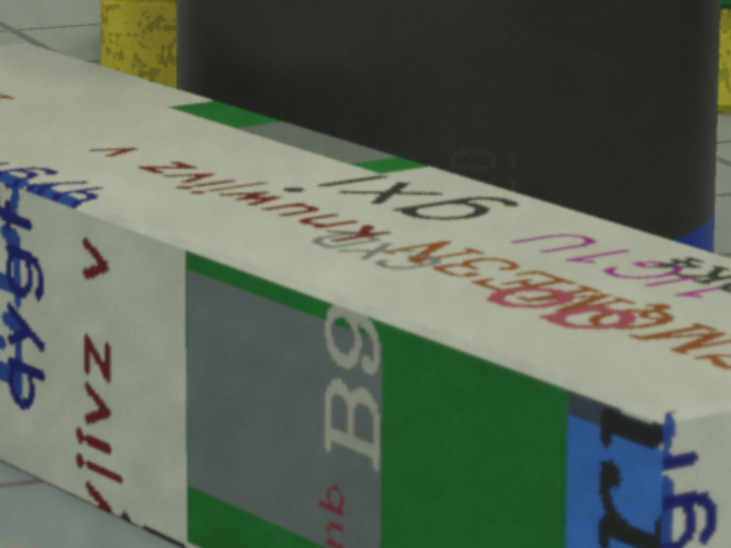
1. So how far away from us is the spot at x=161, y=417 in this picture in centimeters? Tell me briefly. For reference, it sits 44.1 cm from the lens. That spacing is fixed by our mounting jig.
The z-distance from the camera to the spot at x=161, y=417 is 44.1 cm.
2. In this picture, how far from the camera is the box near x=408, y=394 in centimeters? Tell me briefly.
The z-distance from the camera to the box near x=408, y=394 is 40 cm.
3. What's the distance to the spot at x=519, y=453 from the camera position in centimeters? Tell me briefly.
The camera is separated from the spot at x=519, y=453 by 38.6 cm.
